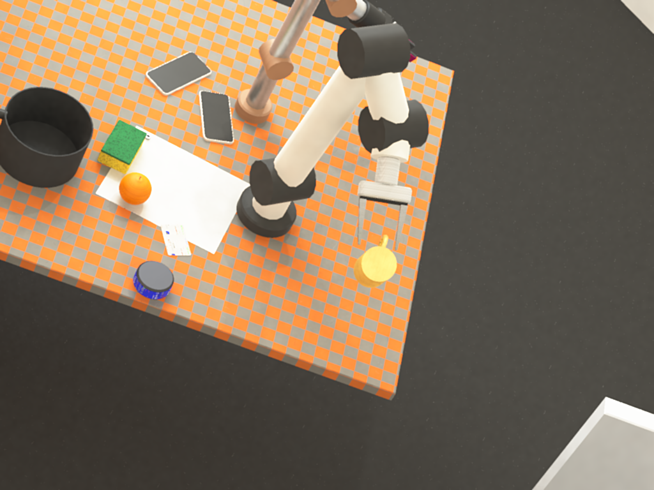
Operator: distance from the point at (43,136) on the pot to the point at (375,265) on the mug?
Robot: 0.87 metres
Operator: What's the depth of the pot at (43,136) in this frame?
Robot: 4.72 metres
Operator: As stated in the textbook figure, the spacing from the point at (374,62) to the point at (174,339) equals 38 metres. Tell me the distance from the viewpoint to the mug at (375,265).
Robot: 4.37 metres
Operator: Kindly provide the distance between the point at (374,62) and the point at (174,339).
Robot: About 1.57 metres, going by the photo. Is 38 metres a typo?
